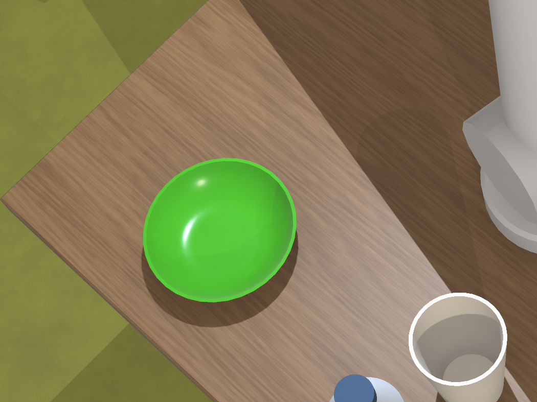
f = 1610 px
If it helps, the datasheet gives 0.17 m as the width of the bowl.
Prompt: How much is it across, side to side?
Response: The span of the bowl from edge to edge is 0.17 m.

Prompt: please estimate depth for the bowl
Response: Along the camera's viewing axis, the bowl is 1.77 m out.

